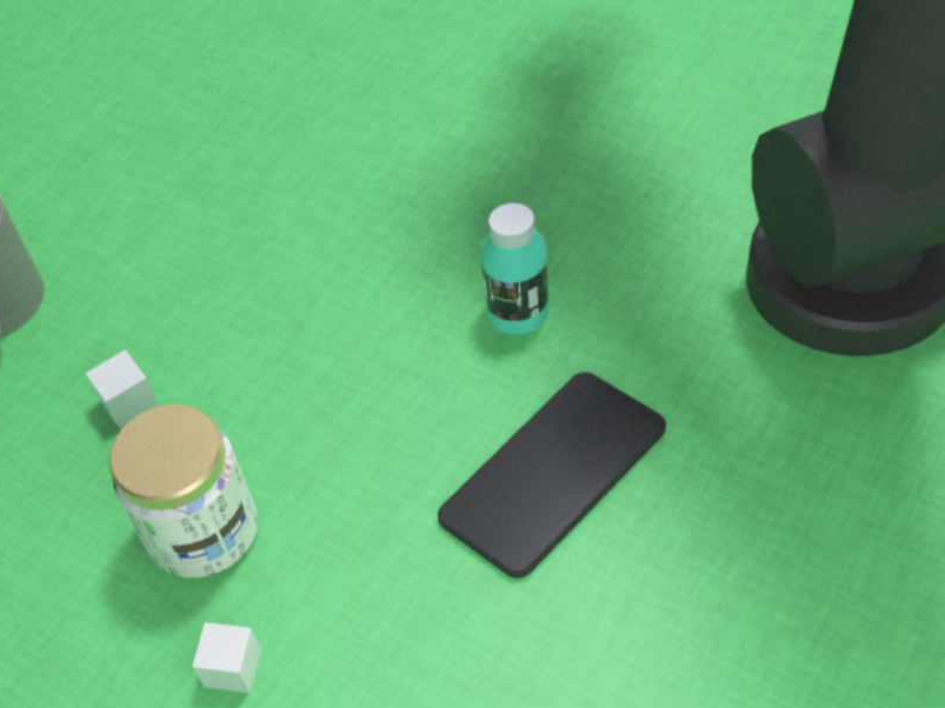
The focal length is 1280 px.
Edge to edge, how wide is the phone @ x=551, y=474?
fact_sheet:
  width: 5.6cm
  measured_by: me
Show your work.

Actual span ≈ 5.6 cm (given)
No estimate is needed, so the answer is 5.6 cm.
